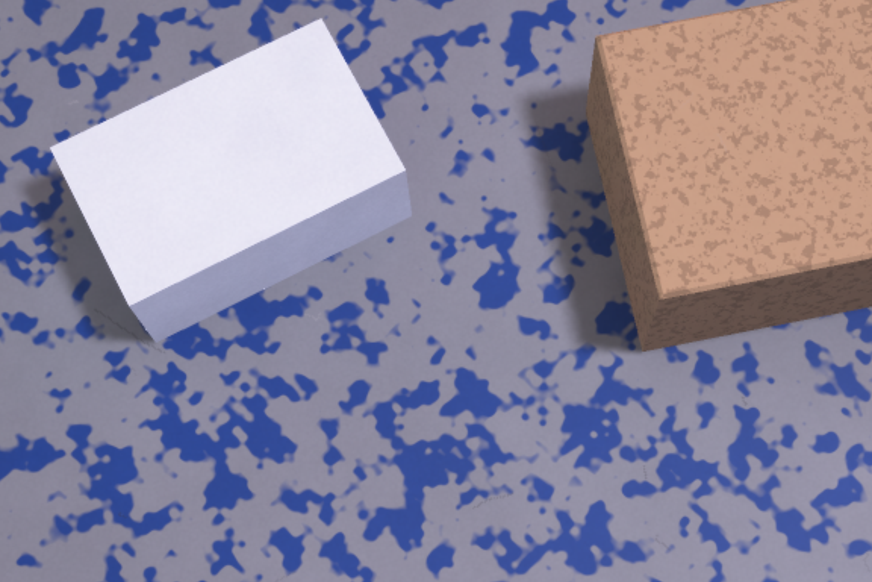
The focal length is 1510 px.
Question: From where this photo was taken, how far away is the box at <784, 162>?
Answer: I'd estimate 28.9 cm.

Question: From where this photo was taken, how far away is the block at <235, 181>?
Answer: Close to 30 cm.

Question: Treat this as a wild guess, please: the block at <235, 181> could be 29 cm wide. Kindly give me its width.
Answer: Something like 6 cm.

